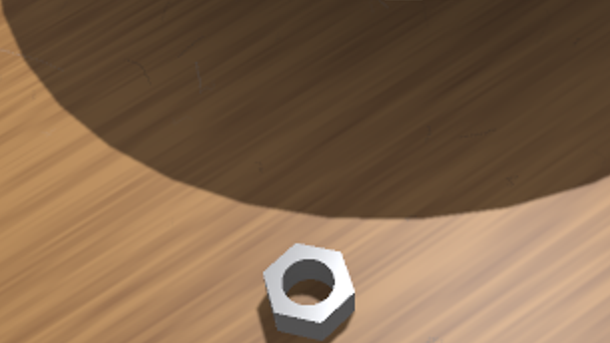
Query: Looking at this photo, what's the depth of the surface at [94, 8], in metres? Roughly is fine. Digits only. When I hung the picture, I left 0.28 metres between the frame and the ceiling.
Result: 0.24
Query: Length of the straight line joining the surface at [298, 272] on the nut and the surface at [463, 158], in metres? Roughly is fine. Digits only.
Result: 0.05
